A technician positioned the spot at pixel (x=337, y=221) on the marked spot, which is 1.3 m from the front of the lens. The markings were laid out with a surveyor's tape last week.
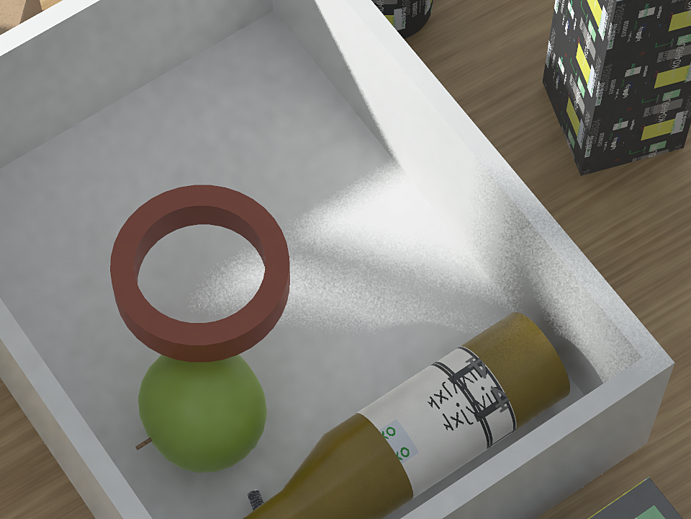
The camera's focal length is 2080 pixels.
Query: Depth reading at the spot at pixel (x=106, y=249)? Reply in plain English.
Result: That's 1.29 m.
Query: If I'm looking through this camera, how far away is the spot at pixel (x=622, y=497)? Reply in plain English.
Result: That's 1.17 m.
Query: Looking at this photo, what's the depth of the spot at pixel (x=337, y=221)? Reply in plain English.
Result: Based on your figure, 1.3 m.
